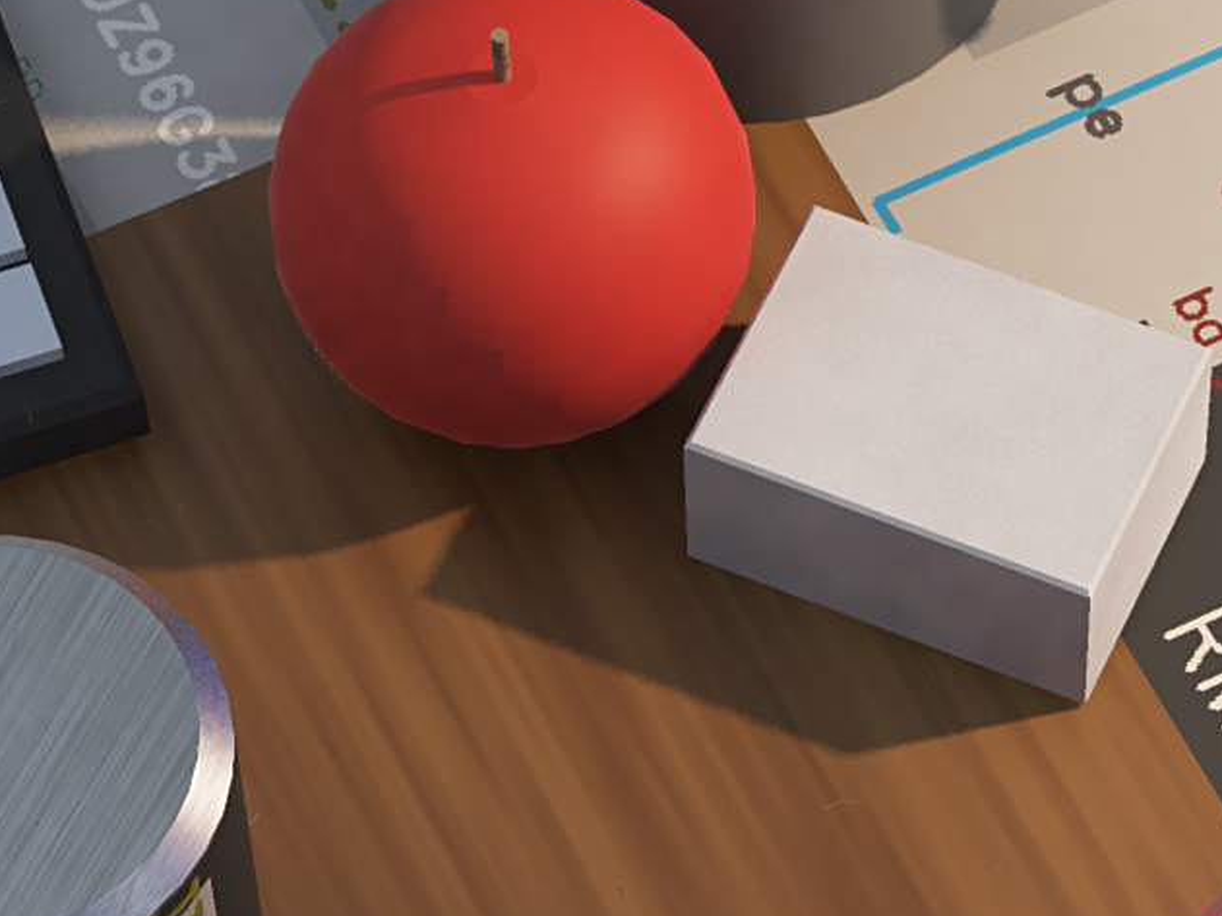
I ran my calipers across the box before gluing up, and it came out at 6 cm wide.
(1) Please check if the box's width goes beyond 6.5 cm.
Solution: nope
